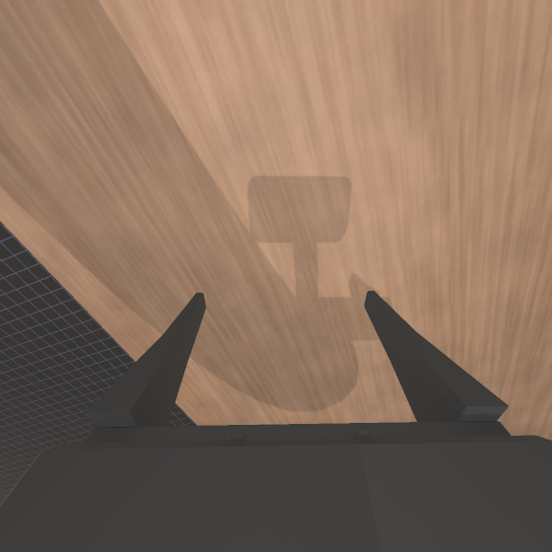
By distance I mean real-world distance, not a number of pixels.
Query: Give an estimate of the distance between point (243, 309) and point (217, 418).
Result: 165 mm
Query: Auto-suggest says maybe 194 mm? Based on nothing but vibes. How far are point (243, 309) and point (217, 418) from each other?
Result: 165 mm
